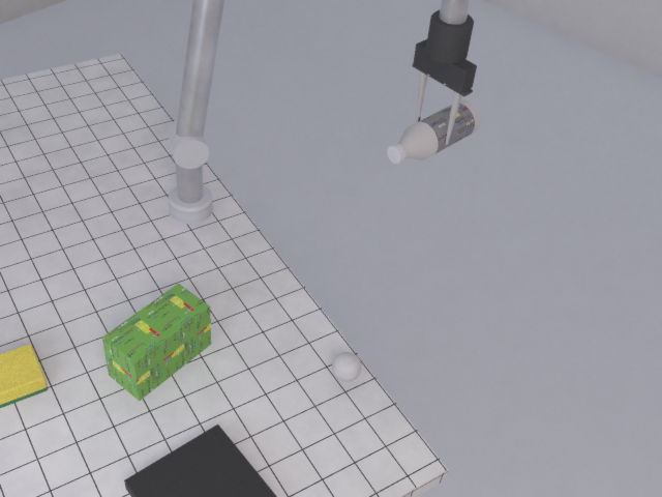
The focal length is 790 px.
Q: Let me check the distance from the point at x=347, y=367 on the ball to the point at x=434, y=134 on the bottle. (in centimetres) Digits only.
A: 45.1
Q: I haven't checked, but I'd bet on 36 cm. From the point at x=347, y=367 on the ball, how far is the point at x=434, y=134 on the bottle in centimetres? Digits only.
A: 45.1
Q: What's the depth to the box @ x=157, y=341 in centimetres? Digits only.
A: 99.2
